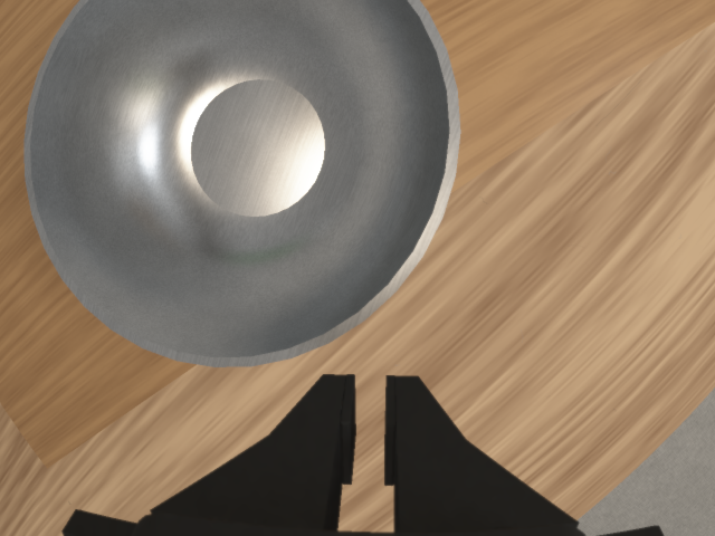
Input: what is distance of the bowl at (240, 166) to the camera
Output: about 17.7 cm
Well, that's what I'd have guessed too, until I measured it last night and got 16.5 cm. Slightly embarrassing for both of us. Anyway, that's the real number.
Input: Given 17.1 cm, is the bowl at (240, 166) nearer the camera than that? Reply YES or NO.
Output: YES
